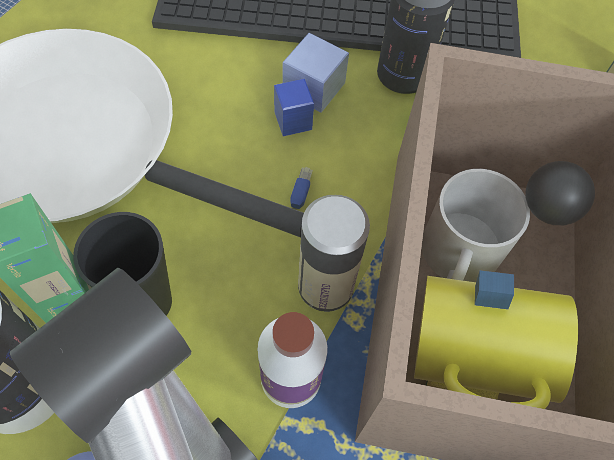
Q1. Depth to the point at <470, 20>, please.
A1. 29.7 inches

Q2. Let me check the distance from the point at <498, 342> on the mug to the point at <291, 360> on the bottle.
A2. 6.1 inches

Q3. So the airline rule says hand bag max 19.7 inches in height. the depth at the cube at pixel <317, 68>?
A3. 26.3 inches

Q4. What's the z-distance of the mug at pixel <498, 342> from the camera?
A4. 18.6 inches

